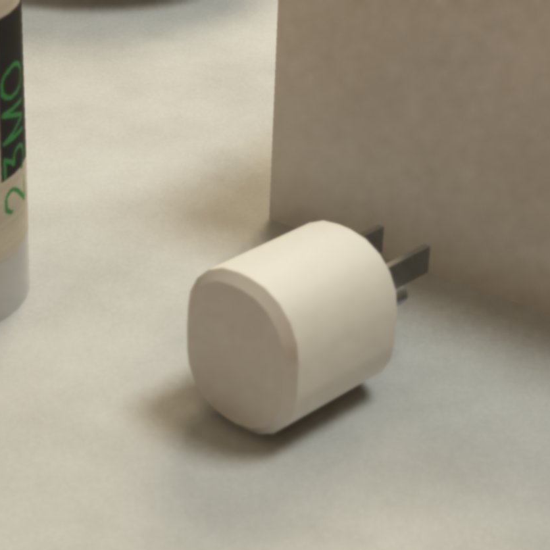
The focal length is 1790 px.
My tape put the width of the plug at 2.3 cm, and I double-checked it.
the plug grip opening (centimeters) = 2.3
